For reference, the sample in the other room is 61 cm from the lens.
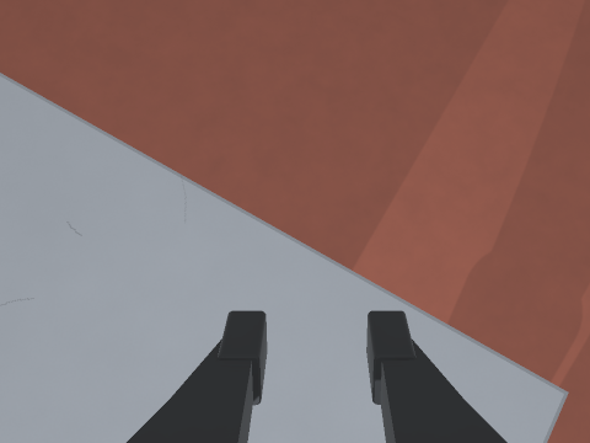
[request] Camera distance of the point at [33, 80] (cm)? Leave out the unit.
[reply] 137.1
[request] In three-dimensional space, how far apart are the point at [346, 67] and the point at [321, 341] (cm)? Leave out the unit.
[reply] 117.4
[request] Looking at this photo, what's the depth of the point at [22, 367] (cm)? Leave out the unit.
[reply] 26.9
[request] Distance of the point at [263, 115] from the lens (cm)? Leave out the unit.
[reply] 134.8
